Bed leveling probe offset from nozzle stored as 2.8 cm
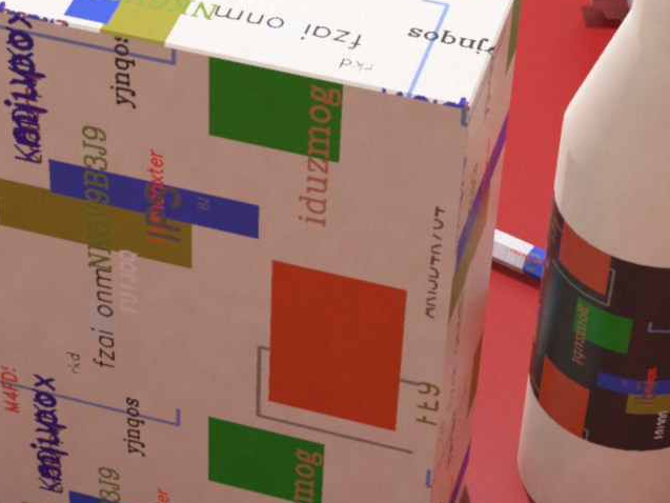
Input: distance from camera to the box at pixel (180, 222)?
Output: Around 61.6 cm
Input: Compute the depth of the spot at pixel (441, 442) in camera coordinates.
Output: Around 65.4 cm
